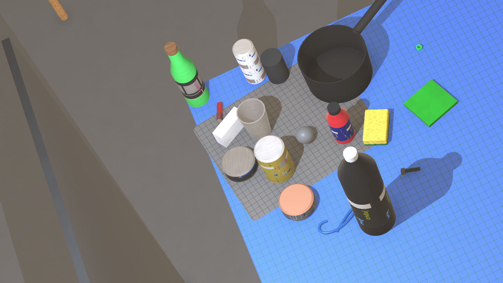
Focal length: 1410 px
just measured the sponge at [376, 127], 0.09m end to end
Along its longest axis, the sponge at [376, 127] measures 0.09m.
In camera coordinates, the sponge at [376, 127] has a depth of 3.35m.
